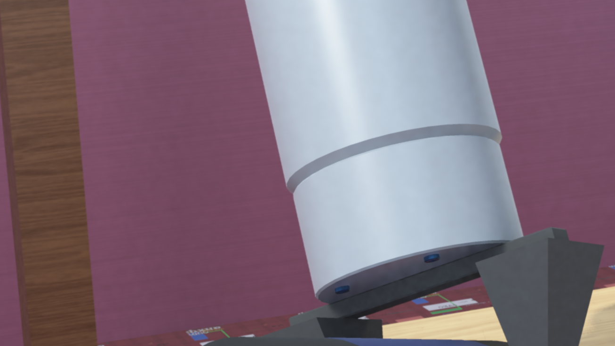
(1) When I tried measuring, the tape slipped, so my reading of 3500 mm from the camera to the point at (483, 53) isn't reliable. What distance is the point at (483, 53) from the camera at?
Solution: around 3620 mm
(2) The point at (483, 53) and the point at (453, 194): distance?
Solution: around 3166 mm
